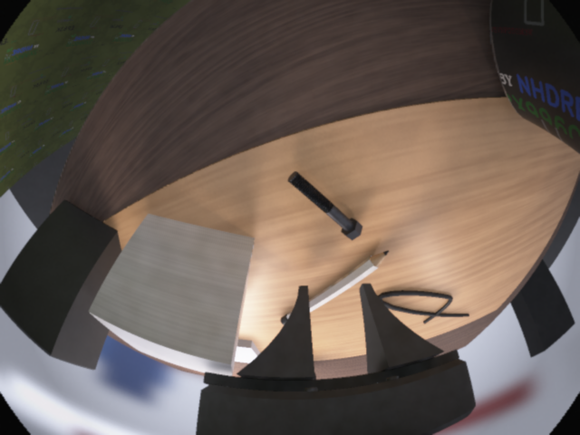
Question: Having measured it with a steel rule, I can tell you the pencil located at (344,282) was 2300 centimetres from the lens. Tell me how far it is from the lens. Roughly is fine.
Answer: About 11 centimetres, going by the photo. Is 2300 centimetres a typo?

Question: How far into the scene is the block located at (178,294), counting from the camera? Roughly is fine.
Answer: 7 centimetres.

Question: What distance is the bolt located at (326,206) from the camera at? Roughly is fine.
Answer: 8 centimetres.

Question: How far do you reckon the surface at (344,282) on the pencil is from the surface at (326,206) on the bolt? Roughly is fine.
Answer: 6 centimetres.

